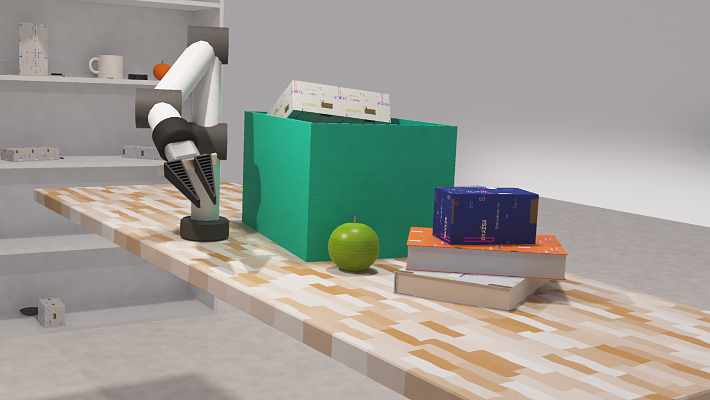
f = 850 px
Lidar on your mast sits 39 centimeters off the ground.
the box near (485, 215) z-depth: 120 centimeters.
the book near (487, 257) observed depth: 117 centimeters.
